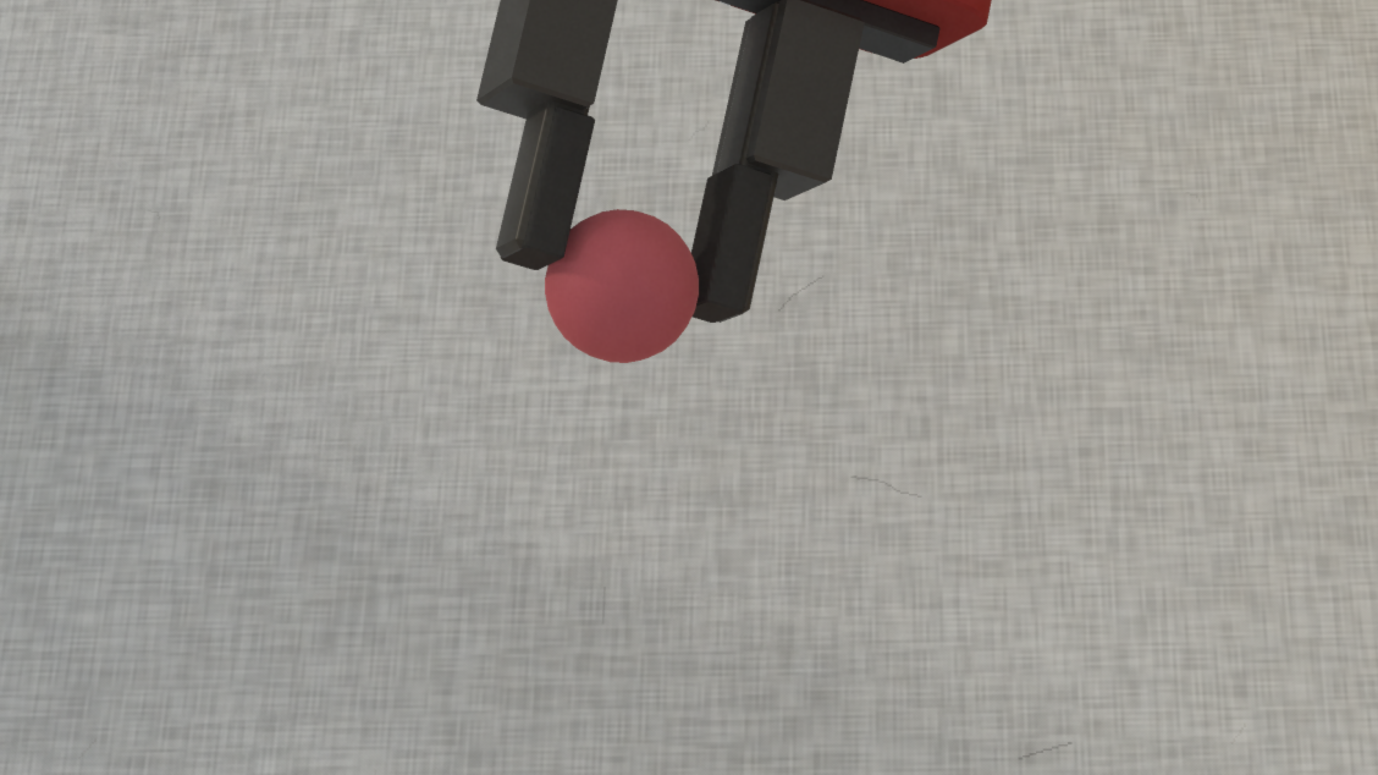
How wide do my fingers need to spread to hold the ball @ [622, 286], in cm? about 3.3 cm
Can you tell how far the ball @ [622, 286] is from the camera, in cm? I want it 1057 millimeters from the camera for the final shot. about 72.8 cm
